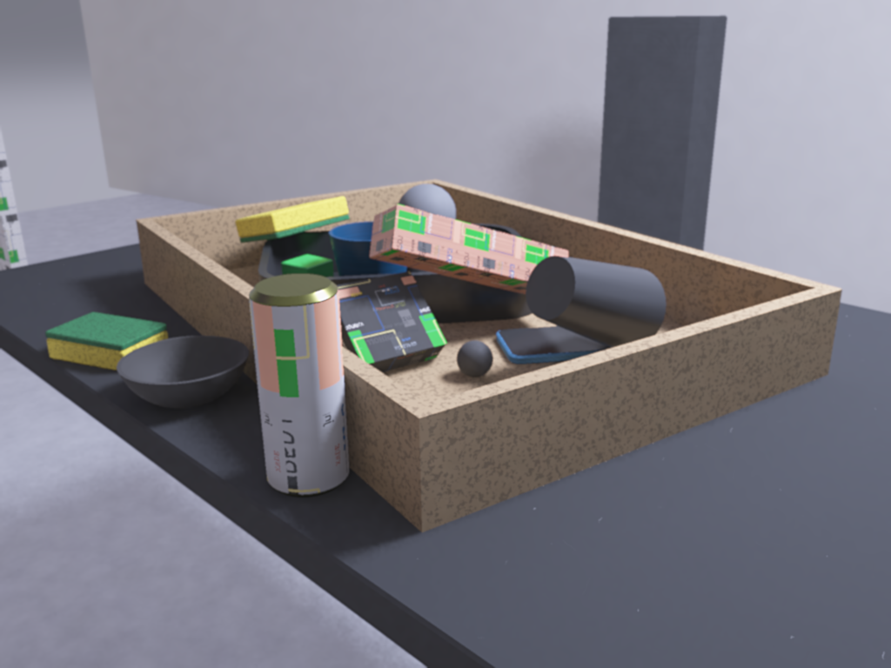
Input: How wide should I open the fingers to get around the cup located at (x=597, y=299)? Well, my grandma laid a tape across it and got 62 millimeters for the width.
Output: 62 millimeters wide.
